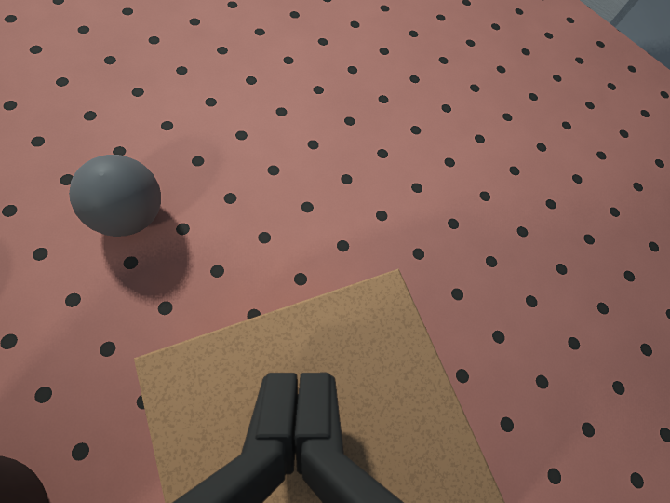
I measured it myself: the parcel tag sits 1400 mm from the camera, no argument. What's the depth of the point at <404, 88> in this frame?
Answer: Maybe 280 mm.
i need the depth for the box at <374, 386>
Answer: 145 mm or so.
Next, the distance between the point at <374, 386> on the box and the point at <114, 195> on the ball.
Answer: 140 mm
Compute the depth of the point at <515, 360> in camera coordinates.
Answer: About 218 mm from the camera.
